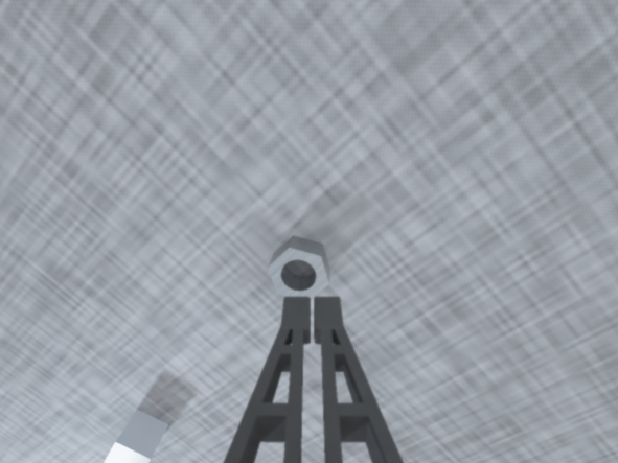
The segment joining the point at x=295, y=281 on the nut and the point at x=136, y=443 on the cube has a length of 5.9 in.
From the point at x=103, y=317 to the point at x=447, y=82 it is 8.4 in.
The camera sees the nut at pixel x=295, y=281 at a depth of 6.8 in.
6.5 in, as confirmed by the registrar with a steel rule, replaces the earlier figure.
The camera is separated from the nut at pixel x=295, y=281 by 6.5 in.
